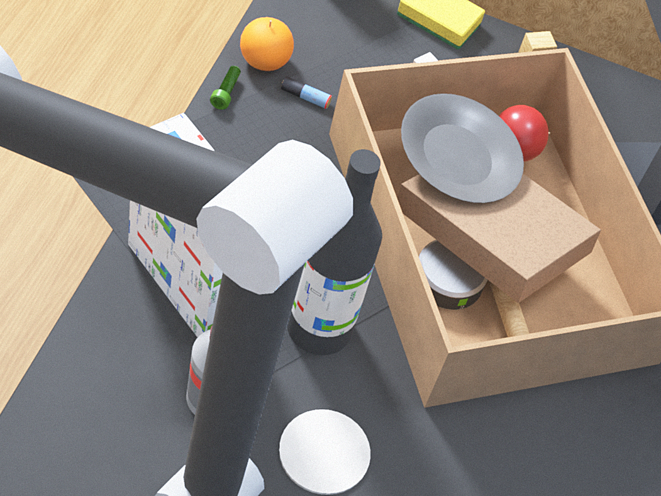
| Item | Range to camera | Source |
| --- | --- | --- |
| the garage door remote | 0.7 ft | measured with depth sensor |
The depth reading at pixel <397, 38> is 5.8 ft.
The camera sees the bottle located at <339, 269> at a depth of 4.3 ft.
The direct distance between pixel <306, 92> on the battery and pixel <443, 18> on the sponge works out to 0.8 ft.
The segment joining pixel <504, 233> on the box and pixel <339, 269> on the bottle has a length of 0.8 ft.
